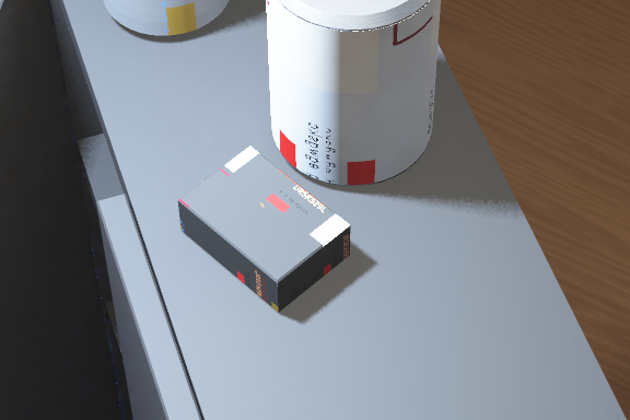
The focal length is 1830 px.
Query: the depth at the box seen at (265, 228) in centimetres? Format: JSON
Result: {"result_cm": 78.7}
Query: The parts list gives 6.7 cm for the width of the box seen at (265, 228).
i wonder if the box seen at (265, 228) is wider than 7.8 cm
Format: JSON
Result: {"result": false}
